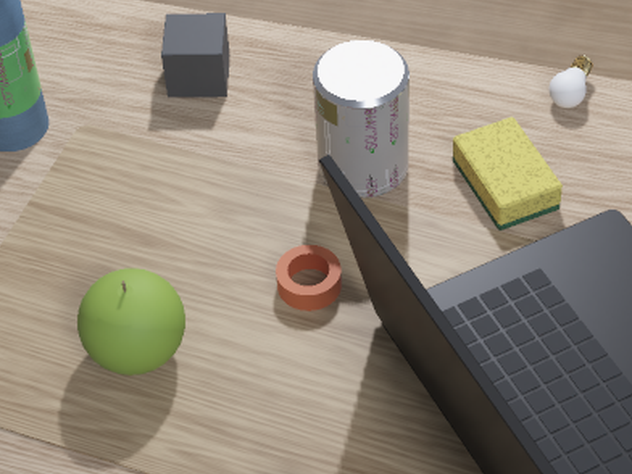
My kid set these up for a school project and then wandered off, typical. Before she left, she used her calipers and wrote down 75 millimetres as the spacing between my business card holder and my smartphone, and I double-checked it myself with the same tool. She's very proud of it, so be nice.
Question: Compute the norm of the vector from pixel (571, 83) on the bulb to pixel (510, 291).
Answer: 216 millimetres.

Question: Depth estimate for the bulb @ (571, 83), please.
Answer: 1331 millimetres.

